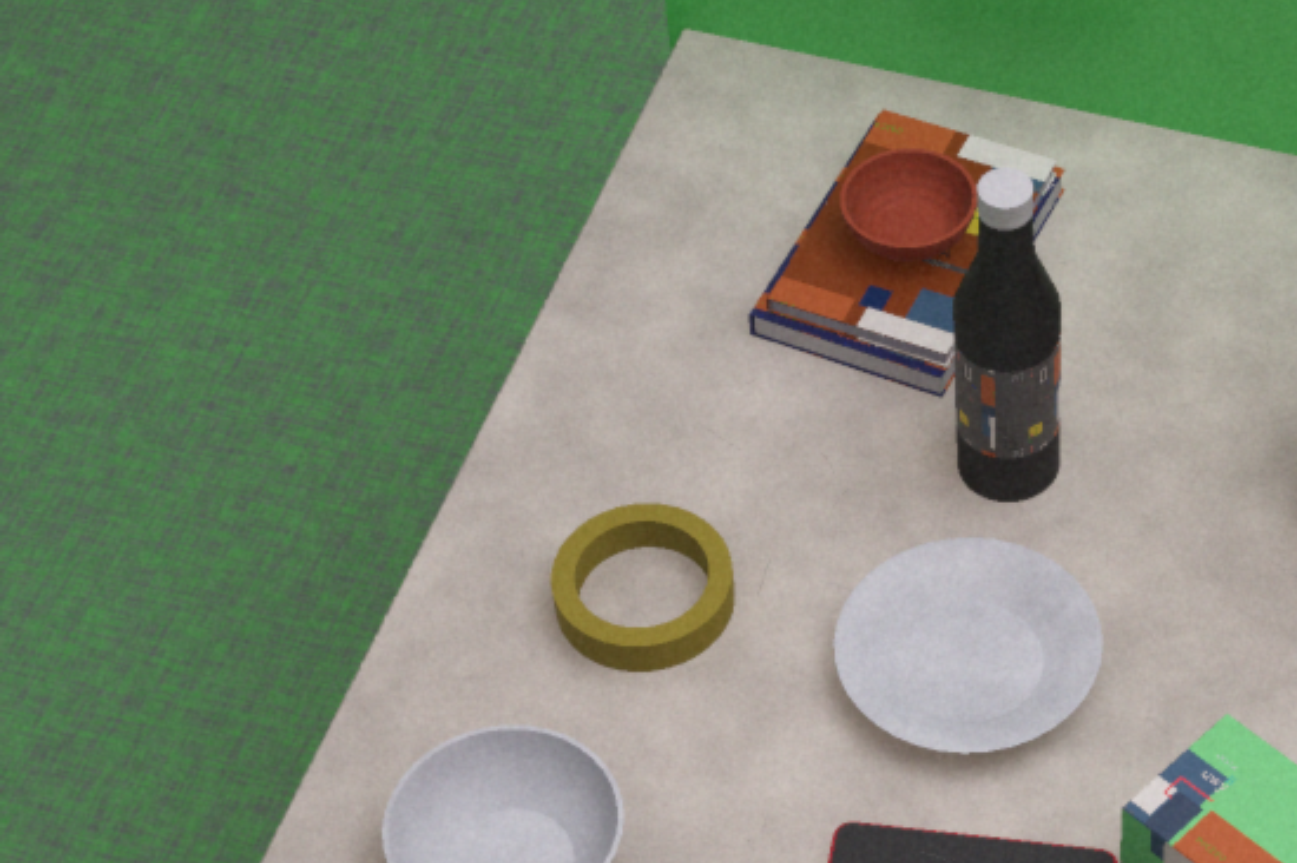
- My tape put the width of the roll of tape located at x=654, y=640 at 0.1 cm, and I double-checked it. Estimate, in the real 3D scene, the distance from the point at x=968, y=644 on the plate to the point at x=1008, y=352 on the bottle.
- about 0.17 m
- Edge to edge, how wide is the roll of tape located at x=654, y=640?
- Roughly 0.1 m. The 0.1 cm figure must have the wrong number or unit.
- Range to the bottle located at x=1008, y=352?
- about 2.07 m
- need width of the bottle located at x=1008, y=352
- about 0.06 m
